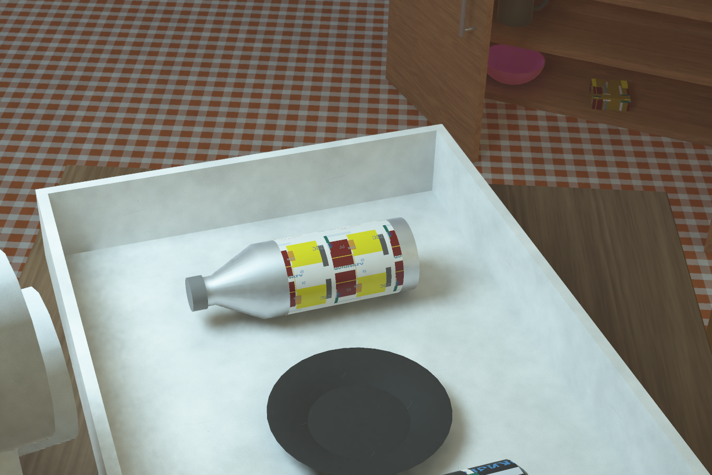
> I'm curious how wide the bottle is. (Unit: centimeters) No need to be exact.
7 centimeters.
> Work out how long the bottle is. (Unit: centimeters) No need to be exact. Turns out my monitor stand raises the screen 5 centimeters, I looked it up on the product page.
21 centimeters.
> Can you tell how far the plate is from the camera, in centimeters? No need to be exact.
101 centimeters.
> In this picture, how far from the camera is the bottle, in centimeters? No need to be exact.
108 centimeters.
